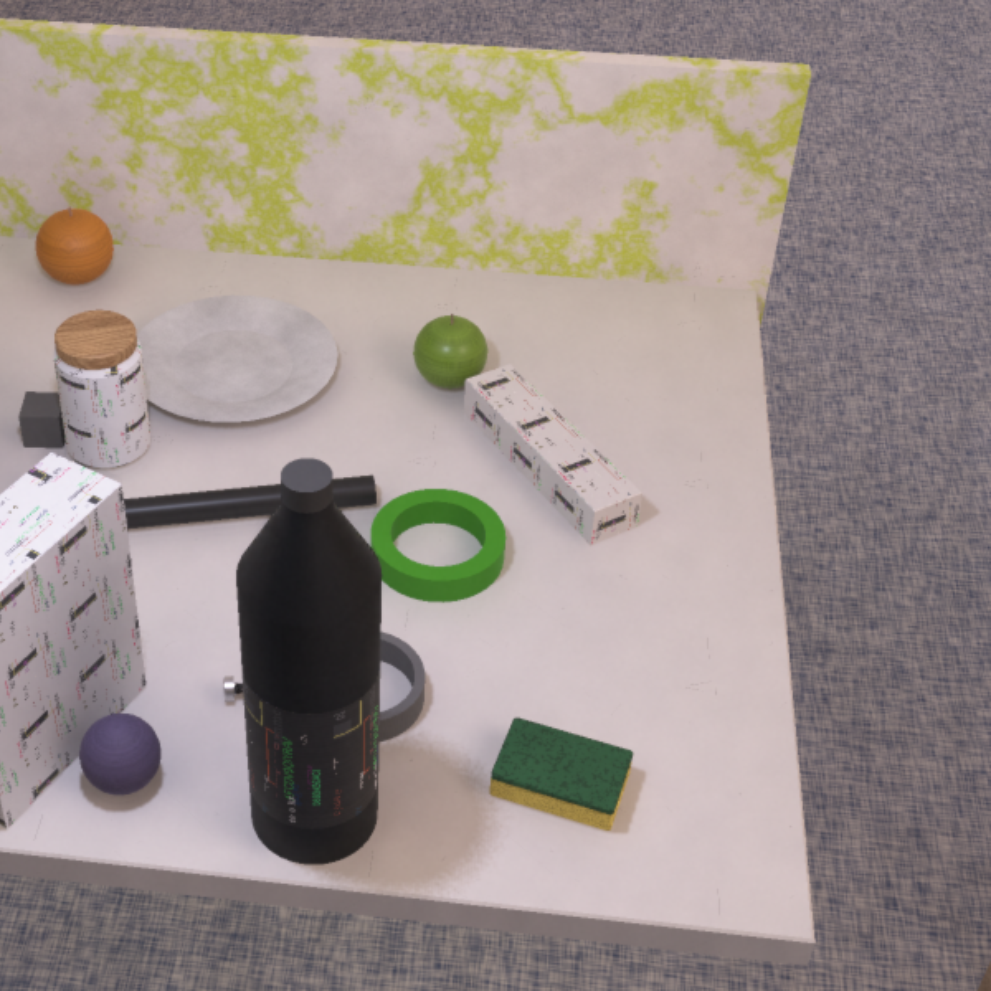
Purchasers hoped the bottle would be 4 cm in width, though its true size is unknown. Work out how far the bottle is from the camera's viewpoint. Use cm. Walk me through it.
True span: about 8.4 cm
Edges: (241, 661), (379, 661)
Apparent span = 379 - 241 = 138 px
Focal length: about 1660 px
Depth = focal length * true span / apparent span = 1660 * 8.4 / 138 = 101.0 cm
